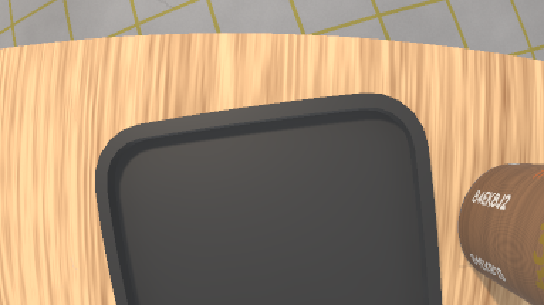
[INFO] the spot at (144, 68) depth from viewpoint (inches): 7
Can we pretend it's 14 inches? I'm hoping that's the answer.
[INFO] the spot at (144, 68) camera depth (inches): 7
